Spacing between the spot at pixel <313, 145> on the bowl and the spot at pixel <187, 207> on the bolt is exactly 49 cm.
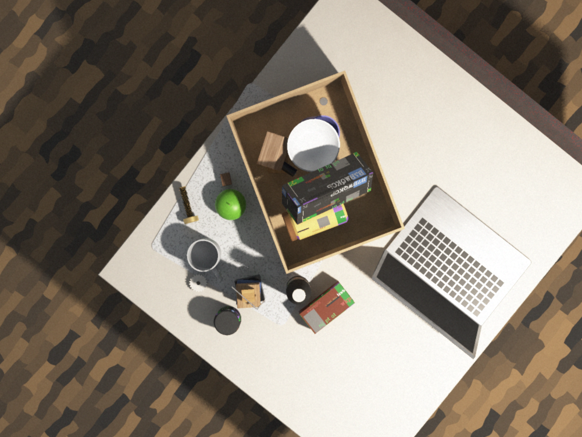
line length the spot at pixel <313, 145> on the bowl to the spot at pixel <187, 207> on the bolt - 49 cm.
